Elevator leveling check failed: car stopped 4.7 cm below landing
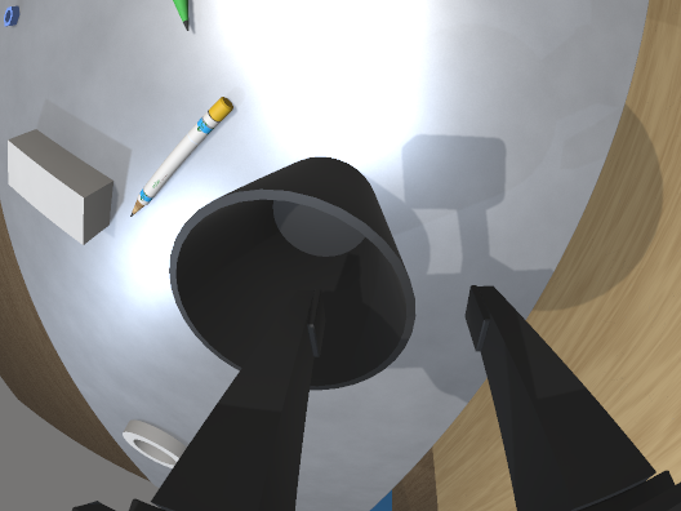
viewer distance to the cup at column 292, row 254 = 18.9 cm
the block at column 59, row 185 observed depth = 16.1 cm
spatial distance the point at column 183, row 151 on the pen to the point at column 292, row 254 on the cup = 8.6 cm
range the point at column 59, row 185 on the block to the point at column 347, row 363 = 21.1 cm
